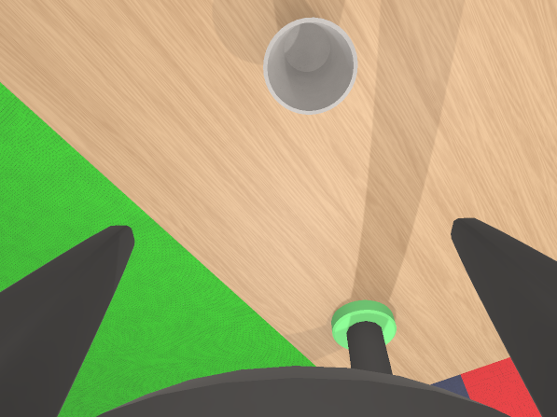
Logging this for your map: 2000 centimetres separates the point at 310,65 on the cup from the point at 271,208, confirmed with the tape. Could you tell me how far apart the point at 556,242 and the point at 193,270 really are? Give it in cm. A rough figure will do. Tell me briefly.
135 centimetres
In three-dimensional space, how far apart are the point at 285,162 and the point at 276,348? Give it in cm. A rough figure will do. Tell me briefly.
Around 164 centimetres, point to point.
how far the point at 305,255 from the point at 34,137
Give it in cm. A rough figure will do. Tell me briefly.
That's roughly 120 centimetres.
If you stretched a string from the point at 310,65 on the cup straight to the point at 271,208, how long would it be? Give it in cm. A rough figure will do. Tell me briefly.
That 2000 centimetres doesn't fit this picture. I'd estimate 17 centimetres.
